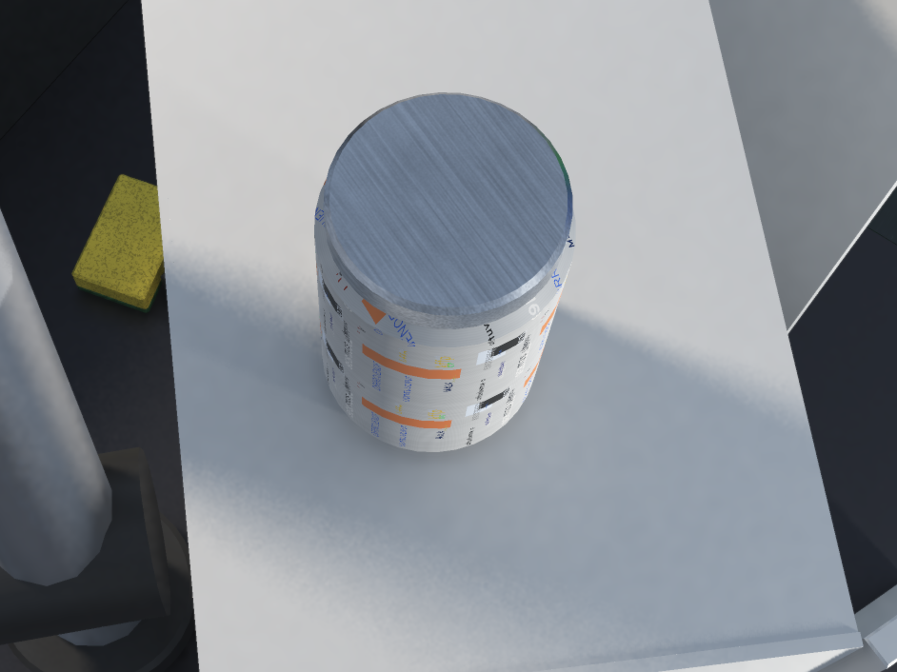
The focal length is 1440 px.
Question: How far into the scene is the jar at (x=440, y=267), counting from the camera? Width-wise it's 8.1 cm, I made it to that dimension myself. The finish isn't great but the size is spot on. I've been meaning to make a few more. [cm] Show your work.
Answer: True span ≈ 8.1 cm, as given
Edge pixels: (317, 272), (568, 272)
Apparent span = 568 - 317 = 251 px
Distance from the camera = focal length × true span / apparent span = 1440 × 8.1 / 251 = 46.5 cm
